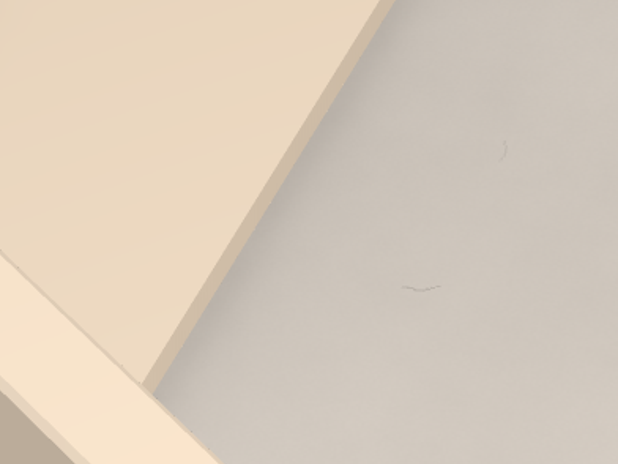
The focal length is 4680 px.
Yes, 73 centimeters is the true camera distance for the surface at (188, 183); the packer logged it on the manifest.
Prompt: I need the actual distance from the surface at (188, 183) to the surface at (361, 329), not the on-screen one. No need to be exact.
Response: Around 4 centimeters.

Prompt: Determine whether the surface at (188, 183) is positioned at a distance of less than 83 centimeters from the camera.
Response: Yes.

